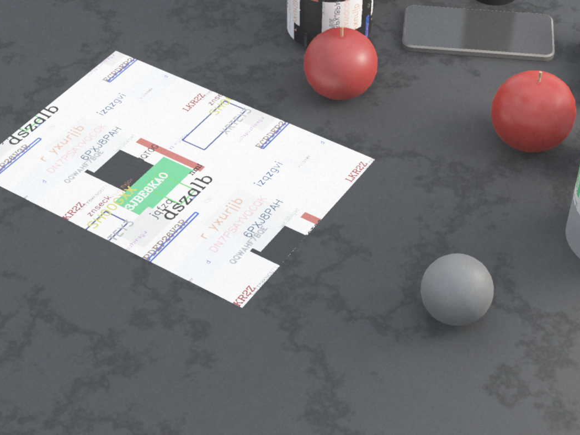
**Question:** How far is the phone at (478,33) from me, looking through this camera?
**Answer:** about 120.5 centimetres

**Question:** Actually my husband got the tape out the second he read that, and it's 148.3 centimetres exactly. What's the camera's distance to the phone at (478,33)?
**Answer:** 148.3 centimetres

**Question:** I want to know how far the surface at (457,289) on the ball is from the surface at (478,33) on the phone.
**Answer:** about 47.5 centimetres

